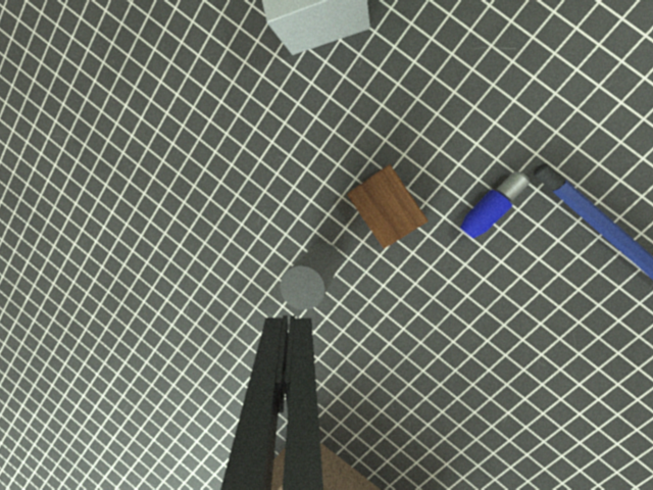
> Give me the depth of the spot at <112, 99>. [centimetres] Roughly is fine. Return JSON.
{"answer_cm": 21}
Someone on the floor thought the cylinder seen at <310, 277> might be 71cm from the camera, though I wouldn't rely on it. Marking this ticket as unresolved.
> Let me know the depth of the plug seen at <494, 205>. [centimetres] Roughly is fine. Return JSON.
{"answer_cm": 18}
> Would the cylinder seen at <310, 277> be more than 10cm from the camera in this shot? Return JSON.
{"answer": true}
